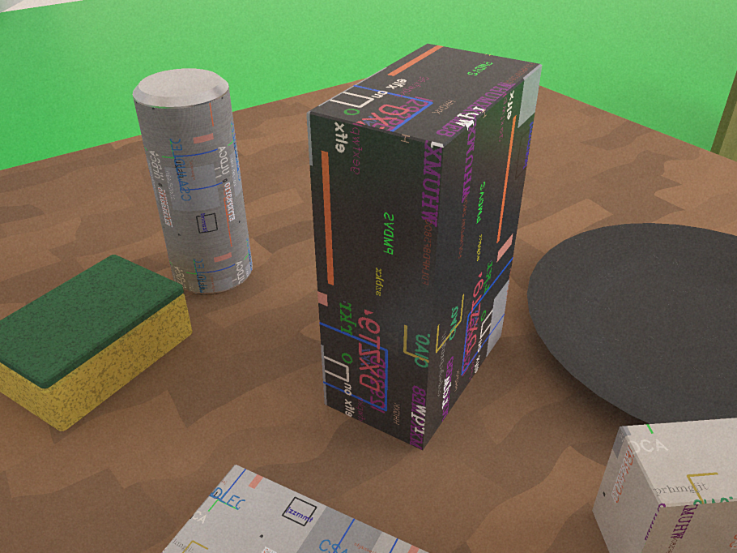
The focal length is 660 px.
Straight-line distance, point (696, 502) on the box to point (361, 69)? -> They're about 304.9 centimeters apart.
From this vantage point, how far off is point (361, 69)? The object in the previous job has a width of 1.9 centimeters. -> The camera is 309.9 centimeters from point (361, 69).
